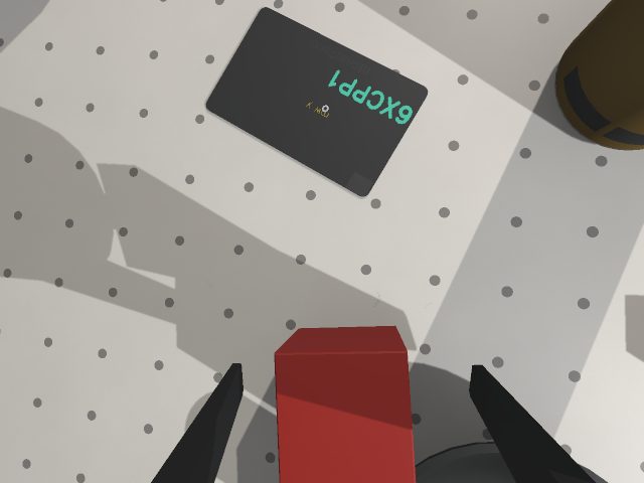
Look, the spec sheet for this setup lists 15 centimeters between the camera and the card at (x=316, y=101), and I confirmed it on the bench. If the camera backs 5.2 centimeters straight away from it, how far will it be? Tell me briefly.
That would be 20.2 centimeters.

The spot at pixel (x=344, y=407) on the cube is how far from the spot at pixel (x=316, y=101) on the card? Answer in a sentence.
A string stretched from the spot at pixel (x=316, y=101) on the card to the spot at pixel (x=344, y=407) on the cube would measure 12 centimeters.

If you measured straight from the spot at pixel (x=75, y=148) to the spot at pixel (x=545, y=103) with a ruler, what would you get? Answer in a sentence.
A string stretched from the spot at pixel (x=75, y=148) to the spot at pixel (x=545, y=103) would measure 20.9 centimeters.

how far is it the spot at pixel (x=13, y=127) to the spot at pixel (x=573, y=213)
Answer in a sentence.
Between the spot at pixel (x=13, y=127) and the spot at pixel (x=573, y=213), the distance is 25.6 centimeters.

